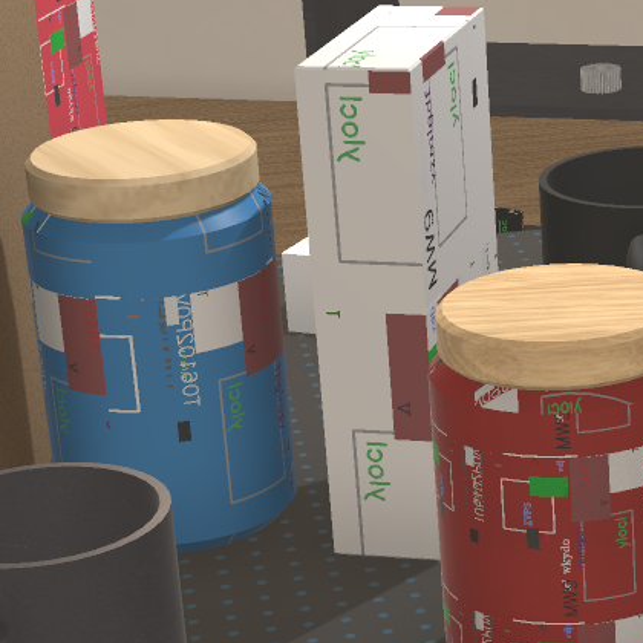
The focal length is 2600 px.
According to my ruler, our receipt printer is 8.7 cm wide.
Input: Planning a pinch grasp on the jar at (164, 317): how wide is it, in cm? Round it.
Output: 8
